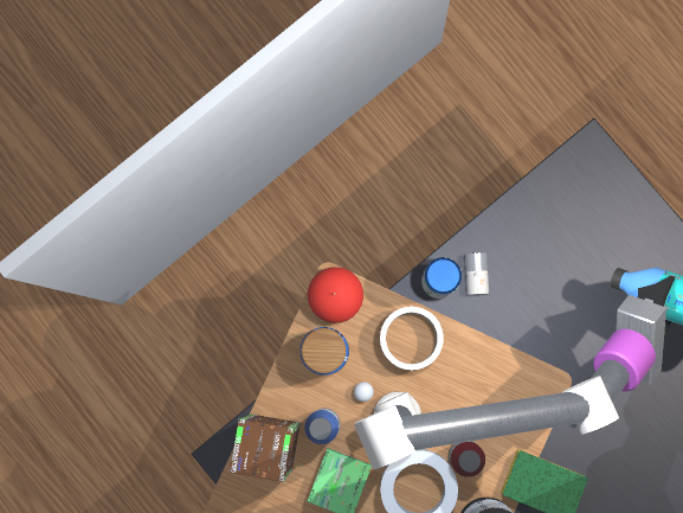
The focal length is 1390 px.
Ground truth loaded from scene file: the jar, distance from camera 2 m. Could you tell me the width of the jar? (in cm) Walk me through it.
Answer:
Depth ≈ 200.0 cm (given)
Opposite edges: (307, 368), (340, 334)
Apparent size = √((340 - 307)² + (368 - 334)²) = 47 px
Real size = depth · apparent size / focal length = 200.0 · 47 / 1390 = 6.8 cm
